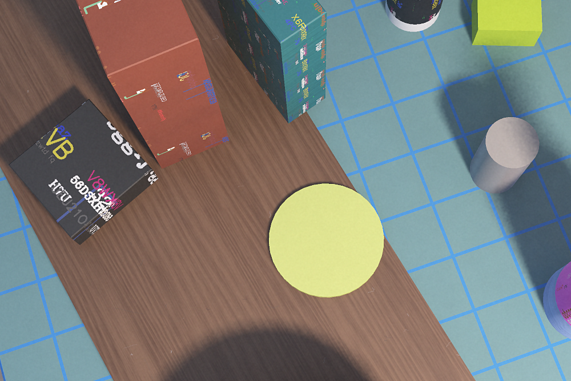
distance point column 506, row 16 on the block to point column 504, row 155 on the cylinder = 136 mm
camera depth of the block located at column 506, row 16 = 764 mm
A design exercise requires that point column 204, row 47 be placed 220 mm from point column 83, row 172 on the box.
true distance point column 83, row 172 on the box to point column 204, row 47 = 146 mm
